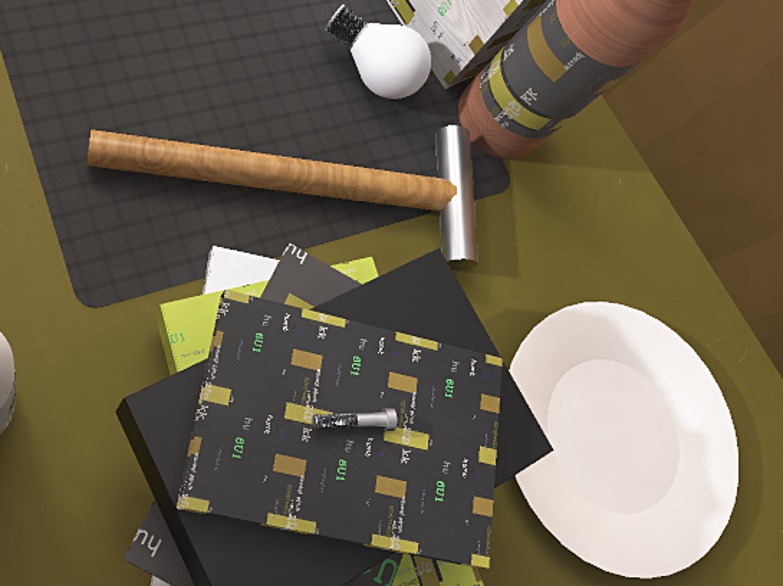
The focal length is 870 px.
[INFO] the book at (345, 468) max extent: 172 millimeters
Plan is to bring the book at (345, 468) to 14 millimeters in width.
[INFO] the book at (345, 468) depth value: 469 millimeters
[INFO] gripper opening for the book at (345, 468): 118 millimeters
